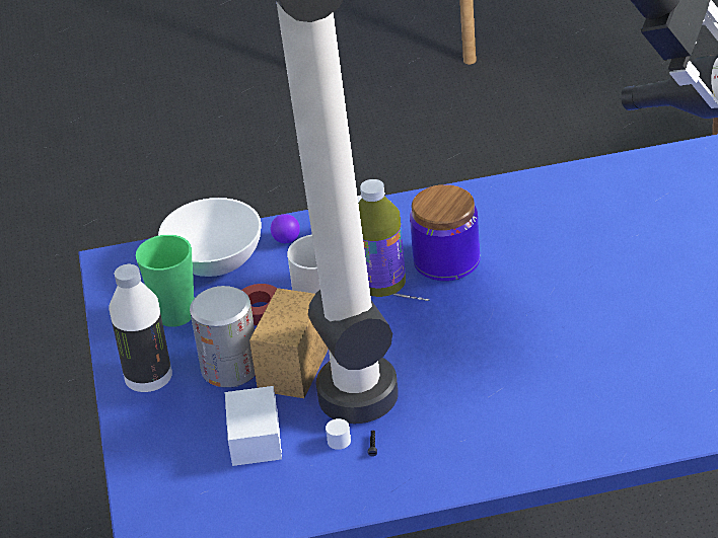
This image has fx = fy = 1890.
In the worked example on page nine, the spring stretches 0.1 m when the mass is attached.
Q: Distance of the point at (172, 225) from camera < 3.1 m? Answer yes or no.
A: yes
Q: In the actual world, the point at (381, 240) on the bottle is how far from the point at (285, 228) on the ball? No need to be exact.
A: That's roughly 0.2 m.
